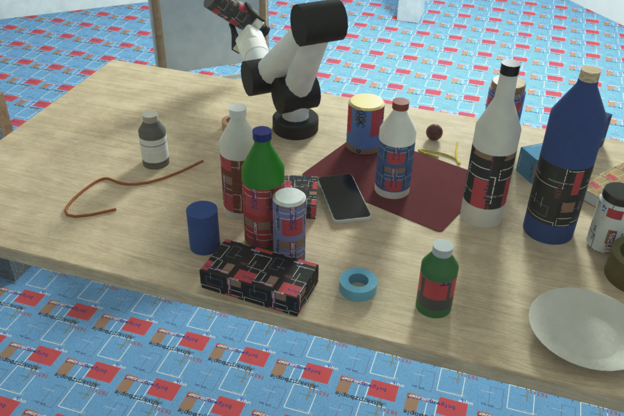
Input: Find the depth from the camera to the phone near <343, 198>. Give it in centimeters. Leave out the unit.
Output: 130.5
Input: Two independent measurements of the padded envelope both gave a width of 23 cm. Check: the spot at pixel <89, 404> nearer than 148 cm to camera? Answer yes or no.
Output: No
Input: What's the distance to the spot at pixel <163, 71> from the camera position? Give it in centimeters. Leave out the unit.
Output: 177.2
